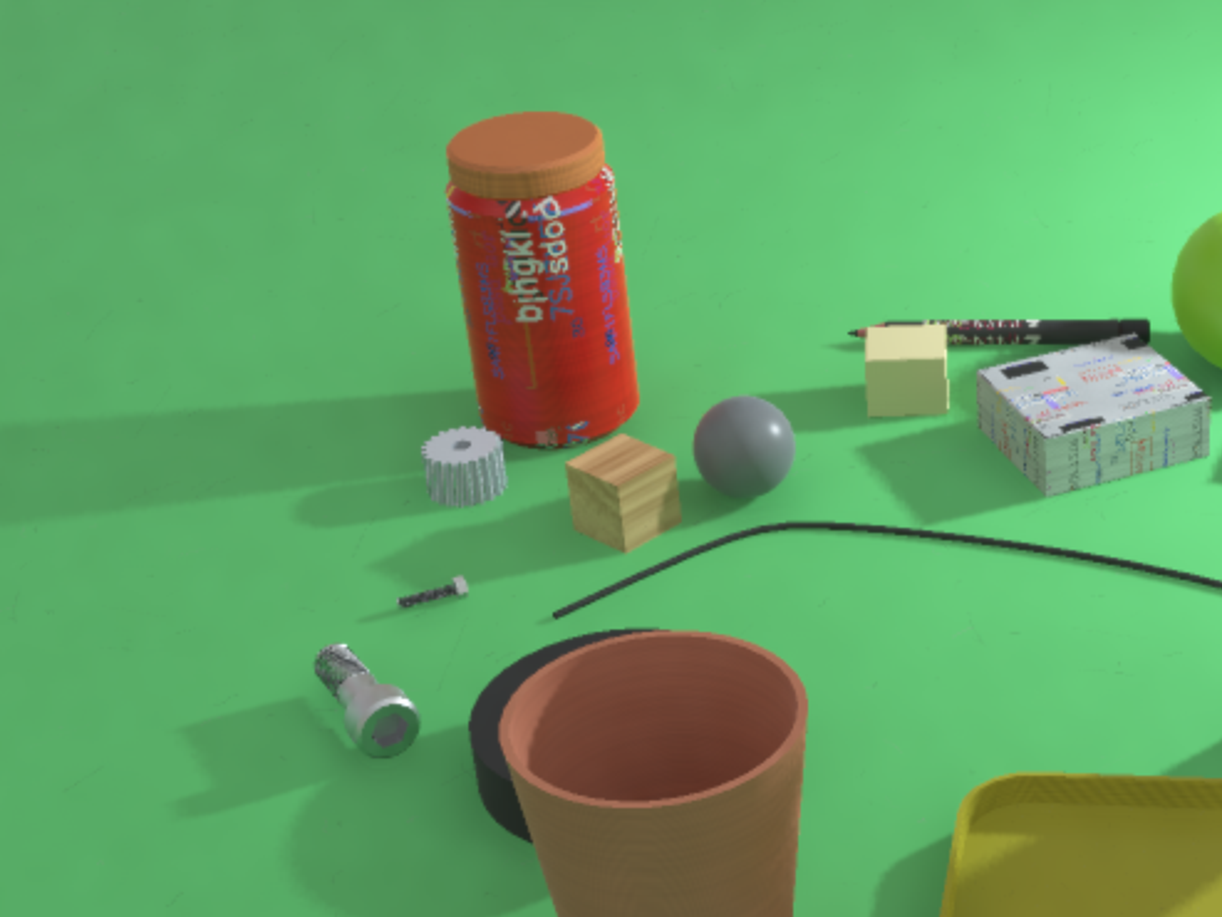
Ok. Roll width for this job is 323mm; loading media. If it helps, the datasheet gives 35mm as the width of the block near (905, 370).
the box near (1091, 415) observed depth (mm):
1040
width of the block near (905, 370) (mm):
35
